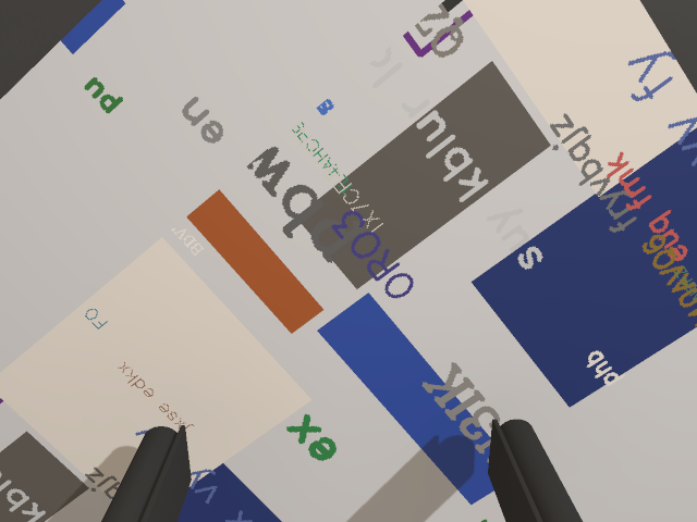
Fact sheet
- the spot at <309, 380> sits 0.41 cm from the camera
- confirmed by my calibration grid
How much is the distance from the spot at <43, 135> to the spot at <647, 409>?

Roughly 15.7 cm

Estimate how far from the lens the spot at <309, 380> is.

0.41 cm can't be right. It looks like about 14.6 cm.

